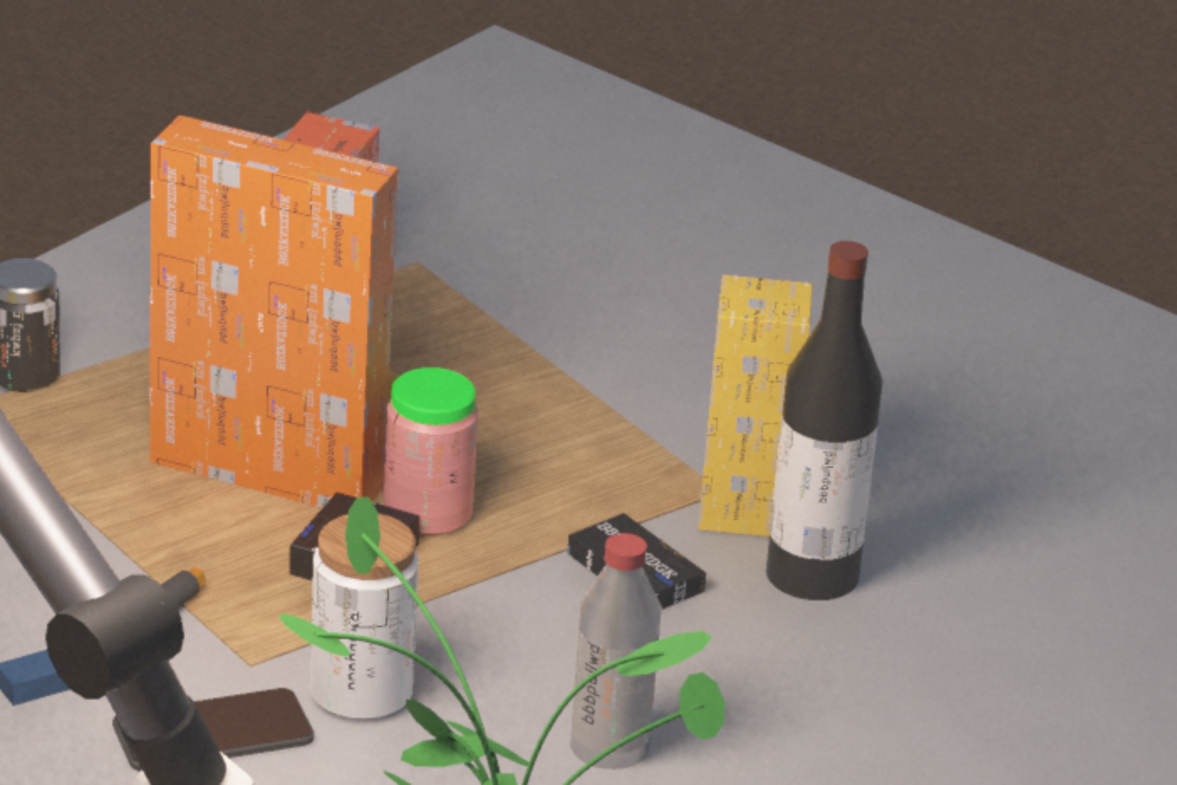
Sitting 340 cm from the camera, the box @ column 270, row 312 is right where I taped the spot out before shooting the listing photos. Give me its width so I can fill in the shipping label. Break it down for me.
Depth ≈ 340.0 cm (from the question)
Endpoints: (151, 307), (391, 317)
Apparent size = √((391 - 151)² + (317 - 307)²) = 240 px
Focal length ≈ 4240 px
Physical size = depth × apparent size / focal length = 340.0 × 240 / 4240 = 19.2 cm
